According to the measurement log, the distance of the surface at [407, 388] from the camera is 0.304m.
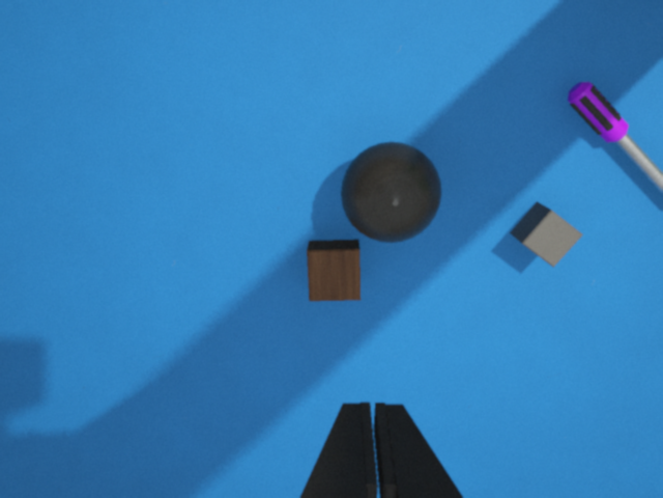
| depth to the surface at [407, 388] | 0.304m |
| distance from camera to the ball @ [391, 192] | 0.223m |
